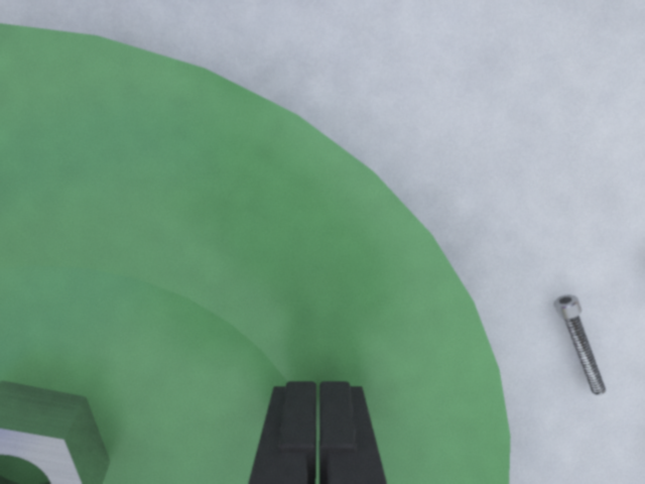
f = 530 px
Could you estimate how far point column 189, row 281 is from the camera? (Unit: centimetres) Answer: About 12.1cm.
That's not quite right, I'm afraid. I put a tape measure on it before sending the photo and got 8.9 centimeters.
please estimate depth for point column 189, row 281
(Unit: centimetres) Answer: 8.9cm.
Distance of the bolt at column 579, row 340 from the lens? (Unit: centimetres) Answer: About 10.5cm.
